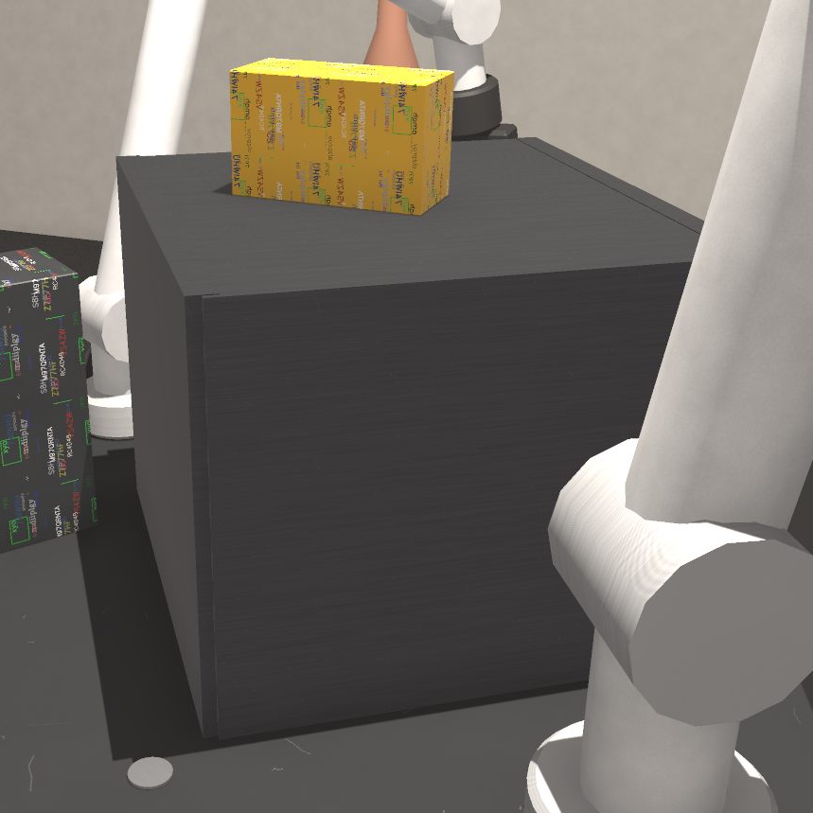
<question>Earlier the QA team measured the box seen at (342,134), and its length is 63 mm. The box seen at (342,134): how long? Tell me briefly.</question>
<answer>It's 63 mm long.</answer>
